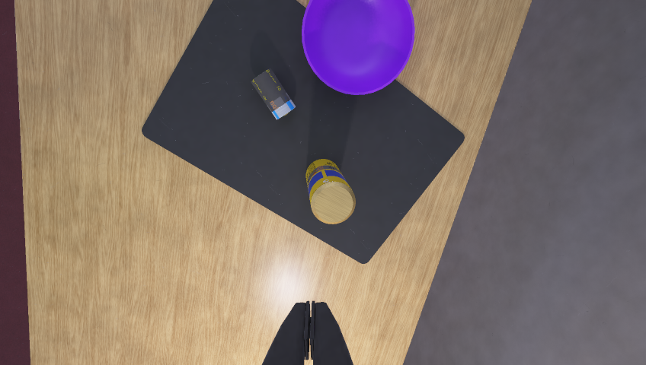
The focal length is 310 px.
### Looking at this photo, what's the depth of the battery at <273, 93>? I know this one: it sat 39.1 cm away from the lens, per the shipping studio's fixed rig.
39.1 cm

